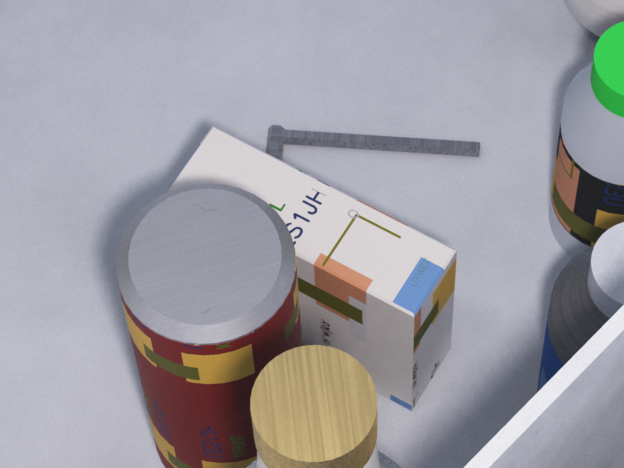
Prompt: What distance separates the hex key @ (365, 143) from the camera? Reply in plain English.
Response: Its depth is about 82.2 centimeters.

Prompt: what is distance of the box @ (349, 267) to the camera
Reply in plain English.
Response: The camera is 71.9 centimeters from the box @ (349, 267).

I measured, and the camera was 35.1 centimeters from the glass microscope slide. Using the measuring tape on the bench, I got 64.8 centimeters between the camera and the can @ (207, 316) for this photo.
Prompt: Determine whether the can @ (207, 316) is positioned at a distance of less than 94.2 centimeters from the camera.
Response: yep

